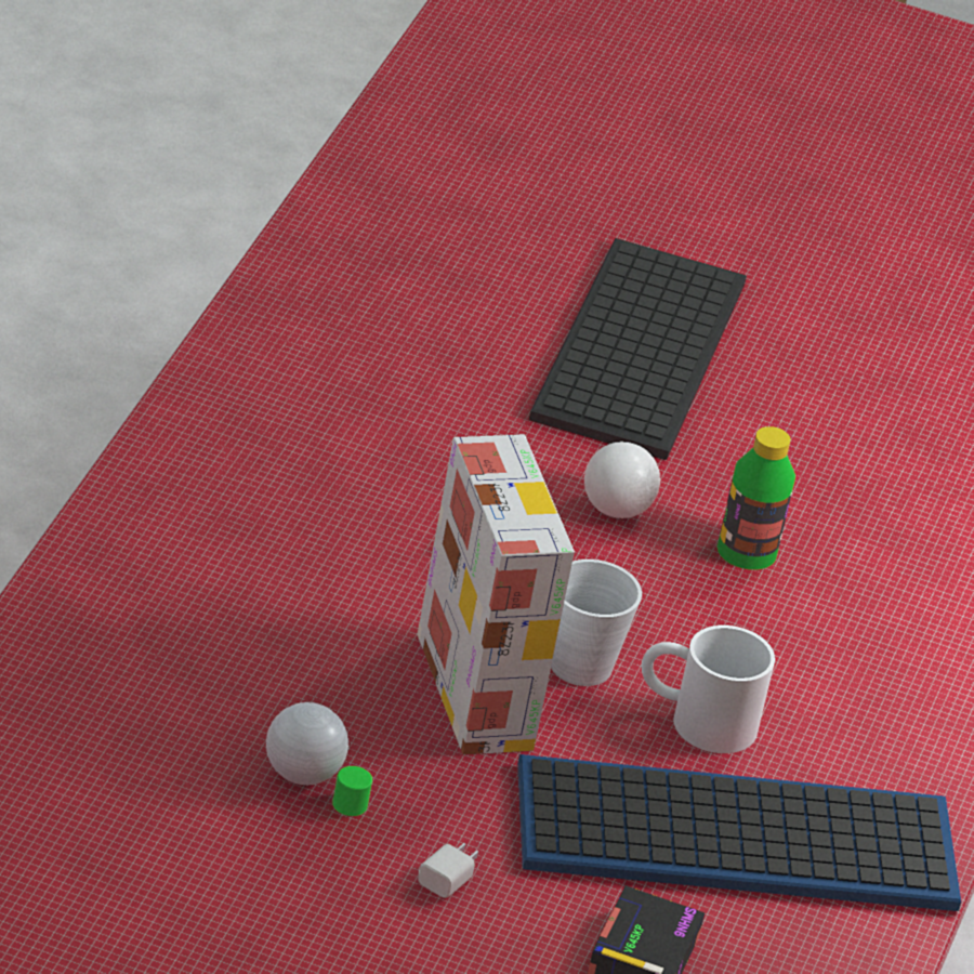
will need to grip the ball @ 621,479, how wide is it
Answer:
The ball @ 621,479 has a width of 0.07 m.
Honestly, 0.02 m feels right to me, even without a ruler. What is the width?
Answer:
The ball @ 621,479 has a width of 0.07 m.
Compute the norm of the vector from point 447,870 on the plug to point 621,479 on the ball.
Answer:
A straight line from point 447,870 on the plug to point 621,479 on the ball would be 0.52 m long.
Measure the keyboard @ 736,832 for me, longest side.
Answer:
Along its longest axis, the keyboard @ 736,832 measures 0.36 m.
